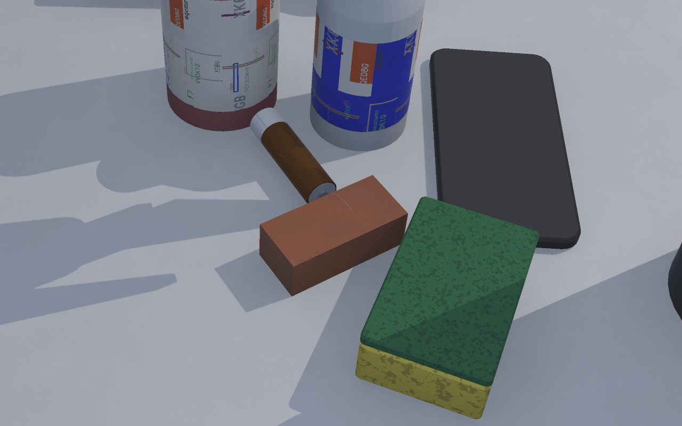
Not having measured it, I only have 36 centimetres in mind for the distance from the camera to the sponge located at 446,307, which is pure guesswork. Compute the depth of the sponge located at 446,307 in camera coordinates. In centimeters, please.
46.9 centimetres.
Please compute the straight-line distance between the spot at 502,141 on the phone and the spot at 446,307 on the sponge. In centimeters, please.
14.9 centimetres.
